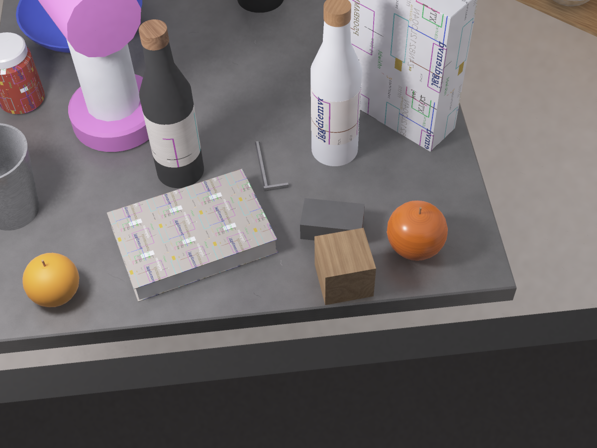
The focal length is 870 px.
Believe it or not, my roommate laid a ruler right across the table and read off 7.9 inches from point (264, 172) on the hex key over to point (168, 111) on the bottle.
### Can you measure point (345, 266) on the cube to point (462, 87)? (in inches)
70.3

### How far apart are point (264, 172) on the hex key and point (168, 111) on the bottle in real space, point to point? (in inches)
7.9

